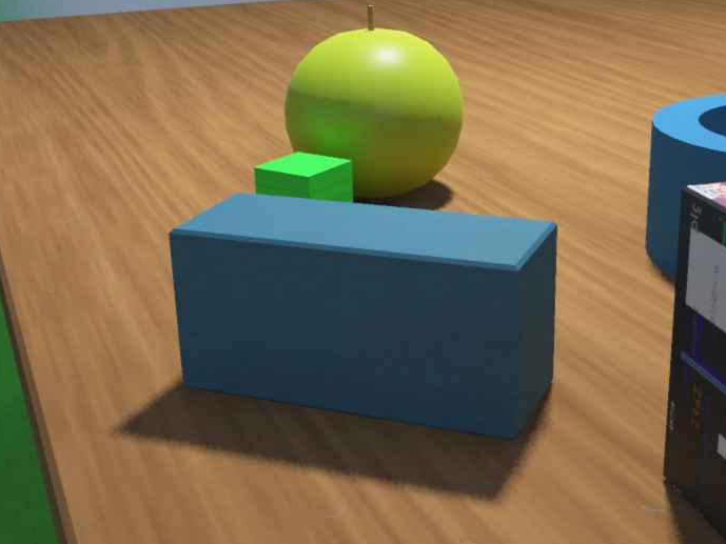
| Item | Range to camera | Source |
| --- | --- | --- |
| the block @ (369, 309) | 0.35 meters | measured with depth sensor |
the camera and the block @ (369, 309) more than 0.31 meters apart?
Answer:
Yes.
